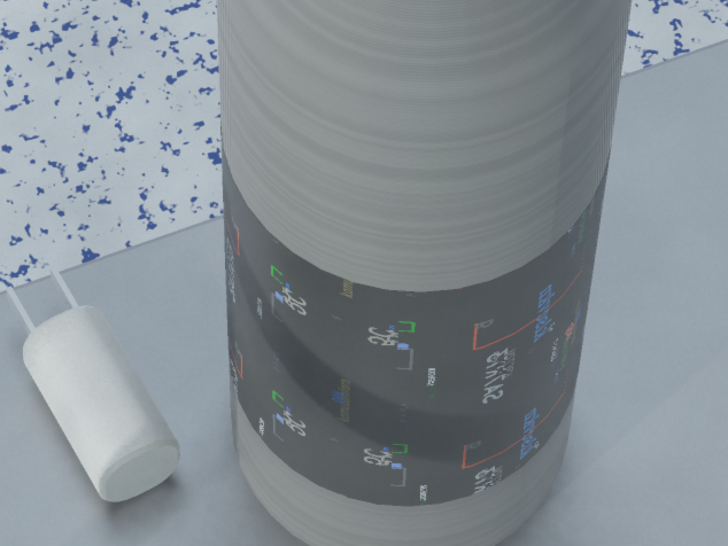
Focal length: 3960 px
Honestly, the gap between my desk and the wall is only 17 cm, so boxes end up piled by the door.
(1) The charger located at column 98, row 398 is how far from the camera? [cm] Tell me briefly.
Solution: Looks like 99.9 cm.
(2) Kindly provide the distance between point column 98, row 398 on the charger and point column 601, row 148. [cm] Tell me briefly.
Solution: About 19 cm.
